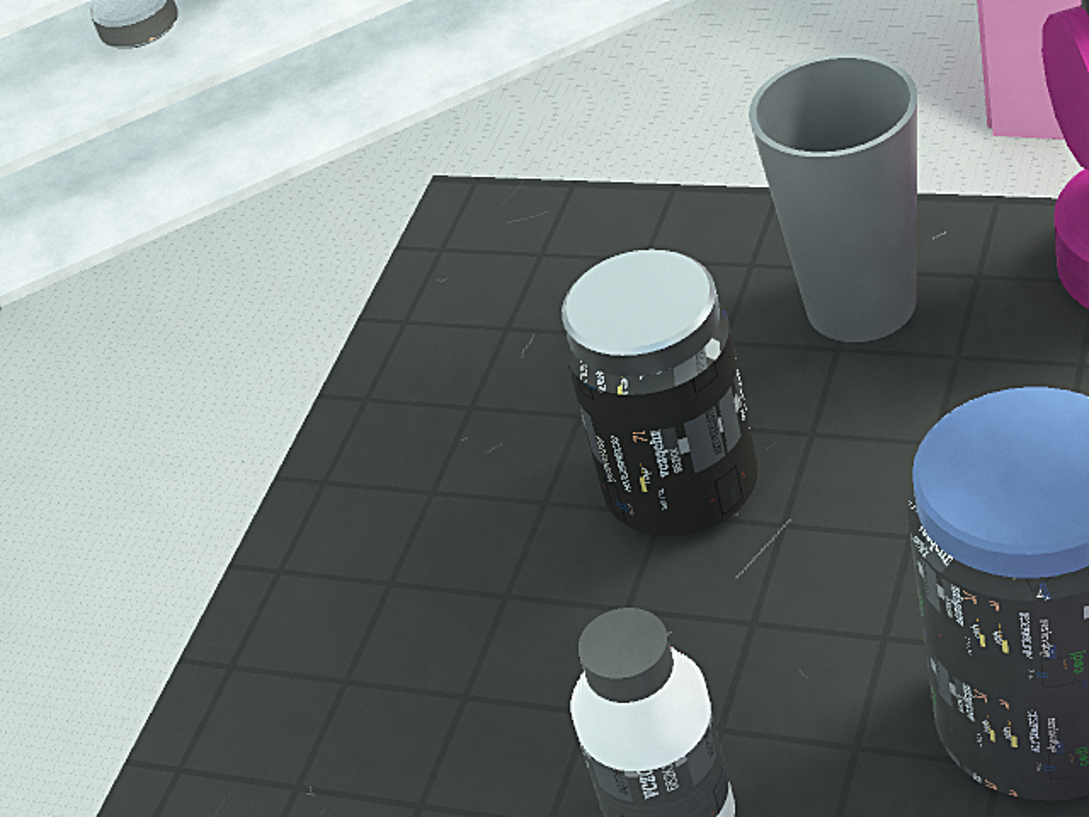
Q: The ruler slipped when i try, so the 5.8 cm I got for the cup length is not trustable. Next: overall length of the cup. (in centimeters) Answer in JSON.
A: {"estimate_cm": 12.2}
